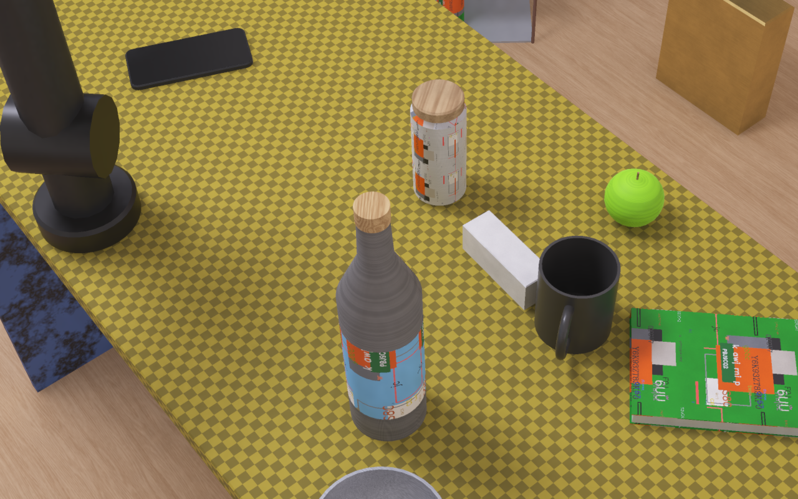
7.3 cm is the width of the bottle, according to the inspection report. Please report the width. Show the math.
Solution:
Real size: about 7.3 cm (given)
No estimate is needed, so the answer is 7.3 cm.
